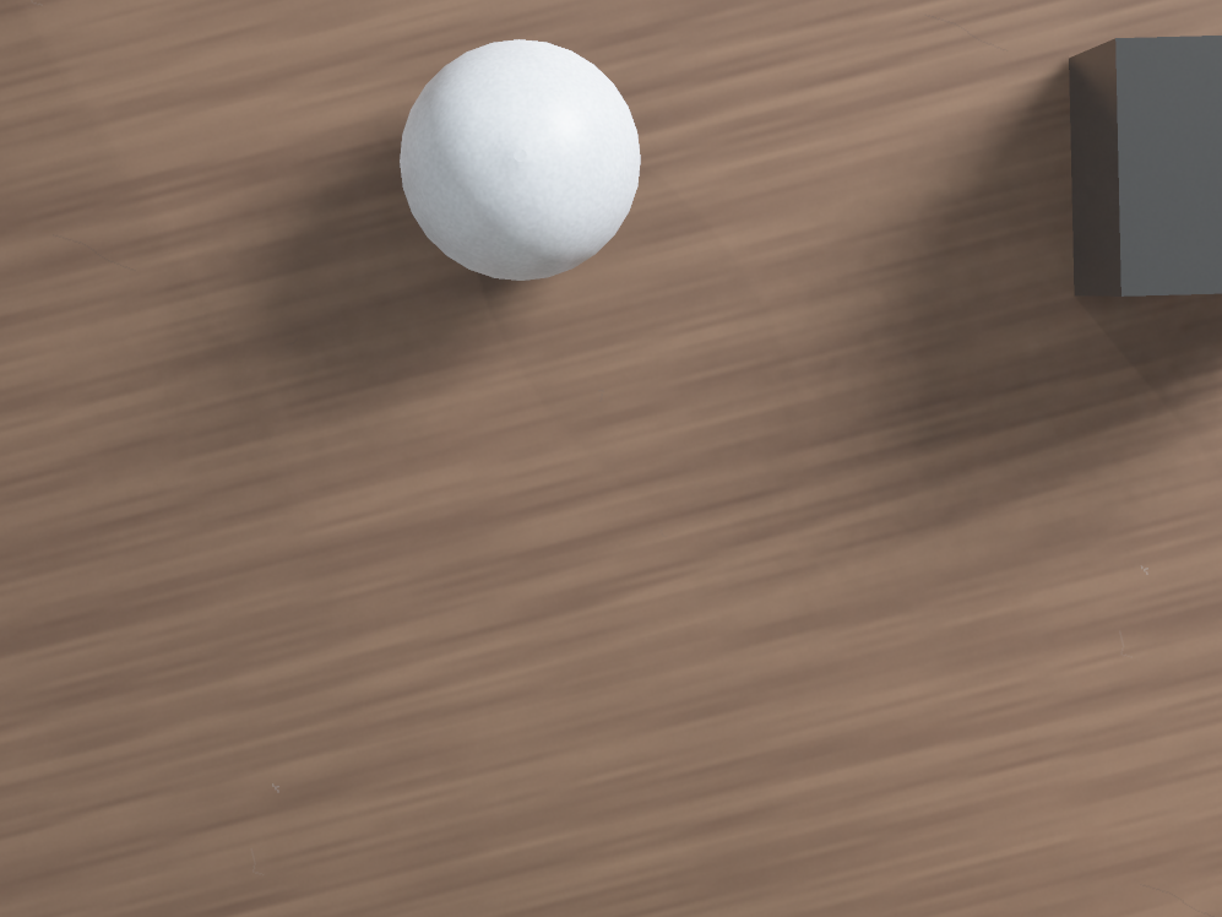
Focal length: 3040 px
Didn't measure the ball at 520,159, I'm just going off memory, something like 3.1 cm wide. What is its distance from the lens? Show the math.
Actual size ≈ 3.9 cm
Endpoints: (435, 244), (604, 75)
Apparent size = √((604 − 435)² + (244 − 75)²) = 239 px
Distance from the camera = focal length × actual size / apparent size = 3040 × 3.9 / 239 = 49.6 cm
